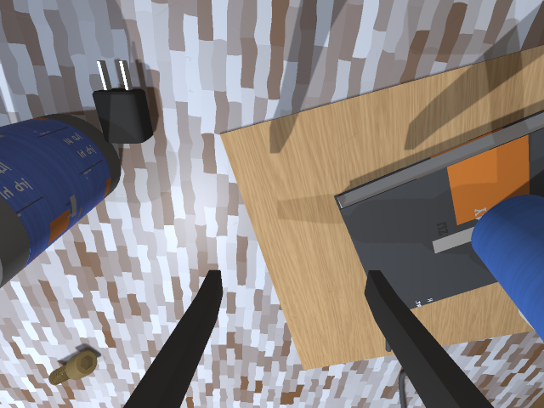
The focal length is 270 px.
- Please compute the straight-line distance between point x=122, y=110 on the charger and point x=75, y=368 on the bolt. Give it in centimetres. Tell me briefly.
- Estimated: 27.5 cm.
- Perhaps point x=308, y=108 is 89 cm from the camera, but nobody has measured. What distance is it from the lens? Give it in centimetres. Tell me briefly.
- 18.2 cm.
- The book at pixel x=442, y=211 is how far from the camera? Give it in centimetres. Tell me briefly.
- Around 19.4 cm.
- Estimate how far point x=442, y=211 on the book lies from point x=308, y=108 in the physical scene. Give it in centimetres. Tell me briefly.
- Straight line: 12 cm.
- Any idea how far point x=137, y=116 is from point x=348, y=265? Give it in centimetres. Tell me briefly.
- Approximately 20.2 cm.
